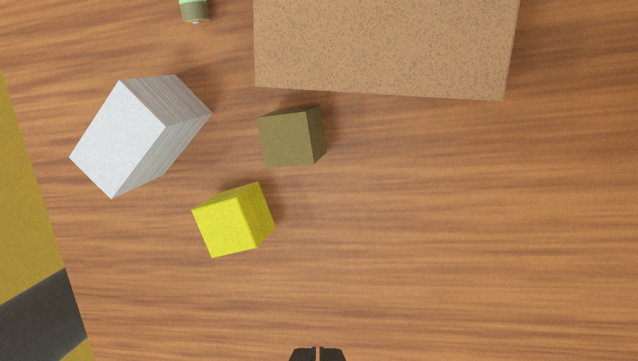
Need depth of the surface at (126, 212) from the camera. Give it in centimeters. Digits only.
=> 28.9
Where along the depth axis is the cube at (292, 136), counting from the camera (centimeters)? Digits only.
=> 21.3
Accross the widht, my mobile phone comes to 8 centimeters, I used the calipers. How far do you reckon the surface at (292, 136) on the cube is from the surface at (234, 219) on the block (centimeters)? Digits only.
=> 5.8
